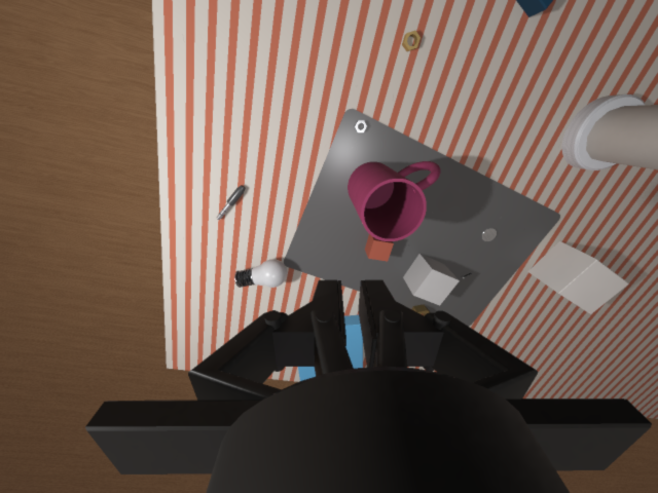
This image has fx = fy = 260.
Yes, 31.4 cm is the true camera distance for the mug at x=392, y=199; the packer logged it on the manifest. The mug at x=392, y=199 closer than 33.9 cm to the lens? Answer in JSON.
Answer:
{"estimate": true}
